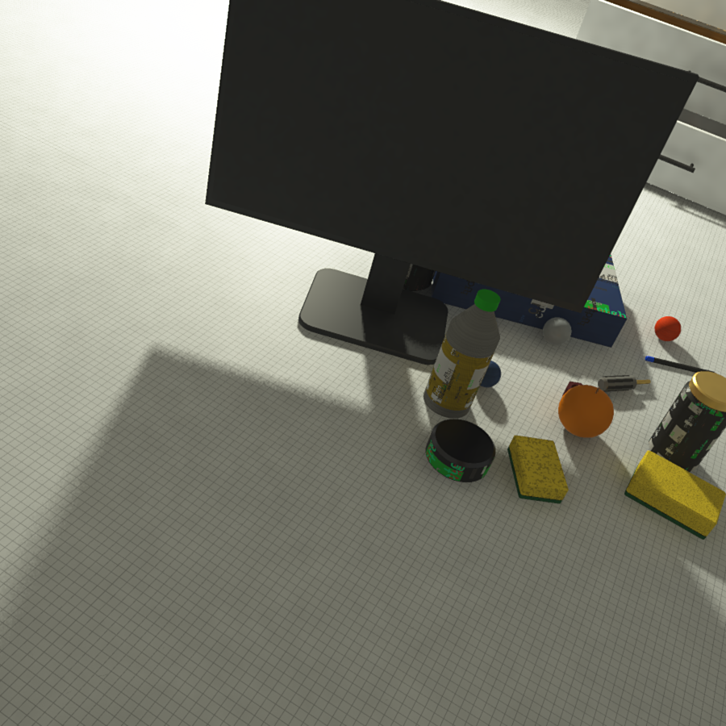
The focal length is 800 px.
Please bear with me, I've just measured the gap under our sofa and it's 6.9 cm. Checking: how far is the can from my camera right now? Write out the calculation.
Real size: about 8.1 cm
Opposite edges: (430, 435), (489, 465)
Size in pixels = sqrt((489 - 430)^2 + (465 - 435)^2) = 66 px
Depth = focal length * real size / size in pixels = 800 * 8.1 / 66 = 98.2 cm
